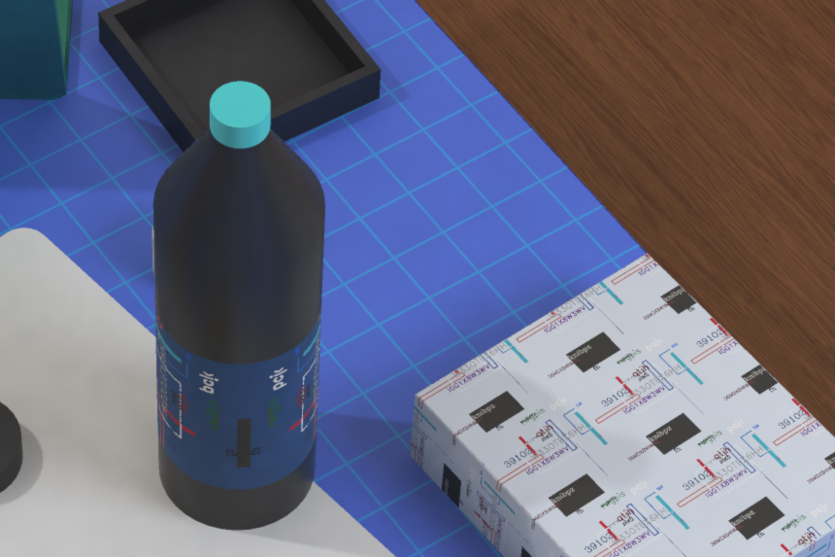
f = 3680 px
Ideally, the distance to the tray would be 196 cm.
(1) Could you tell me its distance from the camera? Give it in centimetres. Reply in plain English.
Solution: The range from the camera to the tray is 224 cm.
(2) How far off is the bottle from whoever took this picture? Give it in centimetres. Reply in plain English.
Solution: The z-distance from the camera to the bottle is 188 cm.
